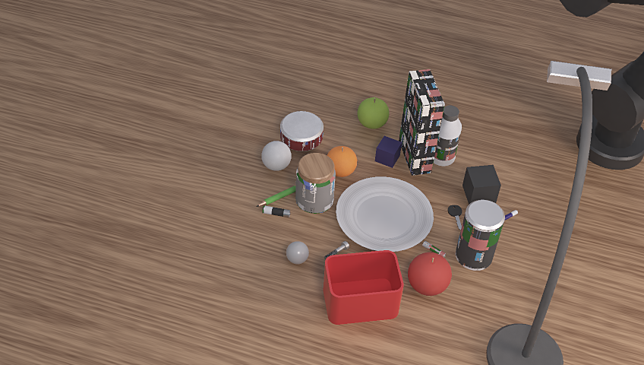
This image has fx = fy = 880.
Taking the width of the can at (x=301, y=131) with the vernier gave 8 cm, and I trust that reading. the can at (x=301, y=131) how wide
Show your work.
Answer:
True size = 8.0 cm (as stated)
Answer: 8.0 cm
